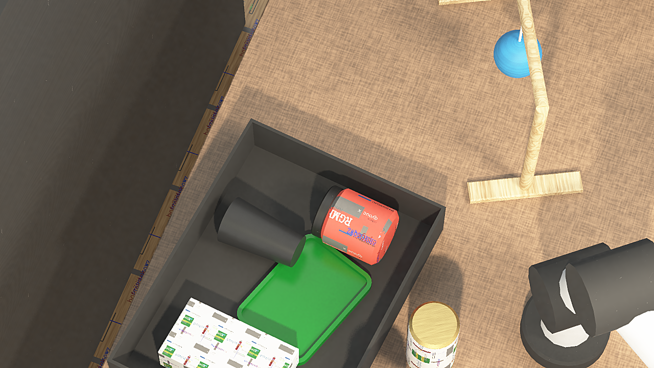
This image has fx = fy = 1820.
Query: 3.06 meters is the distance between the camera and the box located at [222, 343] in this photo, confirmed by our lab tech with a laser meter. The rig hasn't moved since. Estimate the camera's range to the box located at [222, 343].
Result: 3.06 meters.
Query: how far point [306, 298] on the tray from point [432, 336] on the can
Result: Roughly 0.29 meters.
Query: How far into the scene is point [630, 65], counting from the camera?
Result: Roughly 3.37 meters.
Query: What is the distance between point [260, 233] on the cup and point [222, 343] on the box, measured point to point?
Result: Roughly 0.21 meters.
